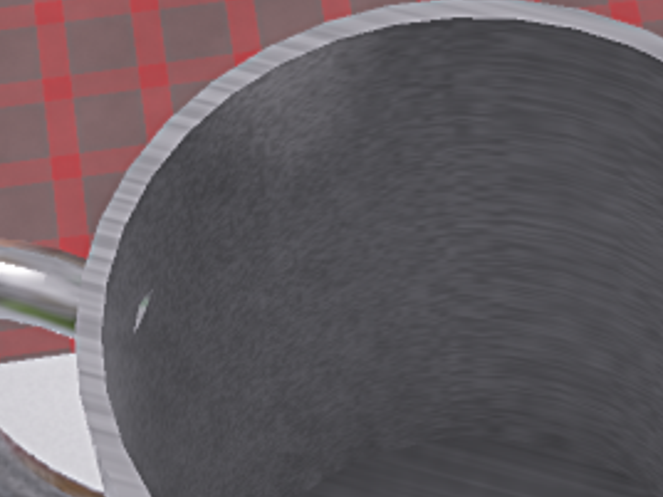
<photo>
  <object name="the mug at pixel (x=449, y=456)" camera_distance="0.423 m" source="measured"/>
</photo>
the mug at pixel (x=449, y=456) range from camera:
0.423 m.
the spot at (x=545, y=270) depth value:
0.381 m.
